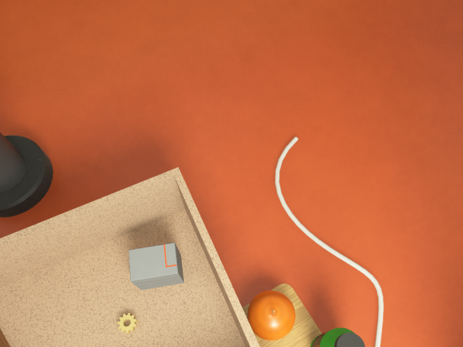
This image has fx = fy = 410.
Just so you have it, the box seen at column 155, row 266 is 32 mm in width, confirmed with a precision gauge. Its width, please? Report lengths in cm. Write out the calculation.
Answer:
Actual size = 3.2 cm (from the question)
So the width is 3.2 cm.
